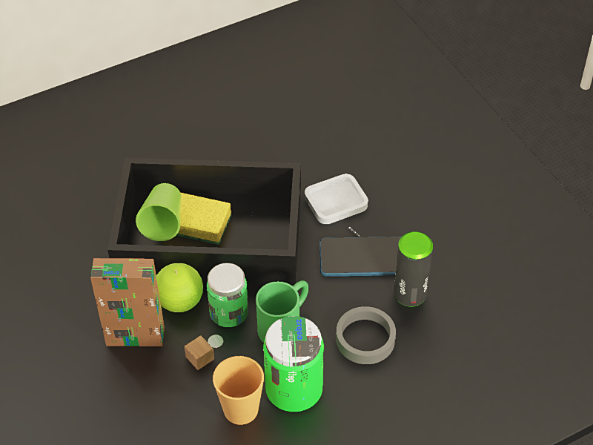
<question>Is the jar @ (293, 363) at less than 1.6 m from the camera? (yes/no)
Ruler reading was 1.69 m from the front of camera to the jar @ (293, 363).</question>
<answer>no</answer>
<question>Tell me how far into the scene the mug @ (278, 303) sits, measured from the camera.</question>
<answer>1.88 m</answer>
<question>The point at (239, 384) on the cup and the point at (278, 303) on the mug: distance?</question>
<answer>0.16 m</answer>
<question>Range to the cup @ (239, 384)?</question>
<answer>1.79 m</answer>
